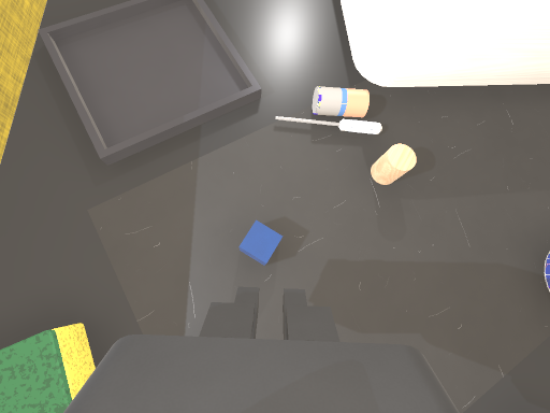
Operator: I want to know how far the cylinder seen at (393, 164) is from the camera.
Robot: Around 237mm
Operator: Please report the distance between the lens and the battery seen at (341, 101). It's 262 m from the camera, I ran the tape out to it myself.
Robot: Roughly 262mm. The 262 m figure must have the wrong number or unit.
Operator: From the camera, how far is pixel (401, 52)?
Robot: Around 258mm
